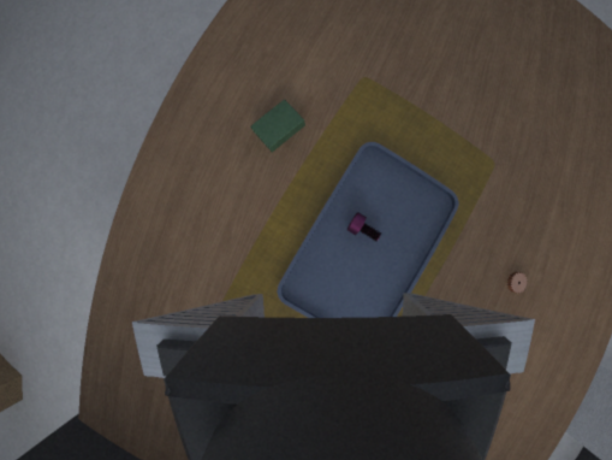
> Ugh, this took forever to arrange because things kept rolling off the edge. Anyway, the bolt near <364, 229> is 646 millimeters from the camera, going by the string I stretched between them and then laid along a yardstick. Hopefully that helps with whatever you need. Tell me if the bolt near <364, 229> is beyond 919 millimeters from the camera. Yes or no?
no
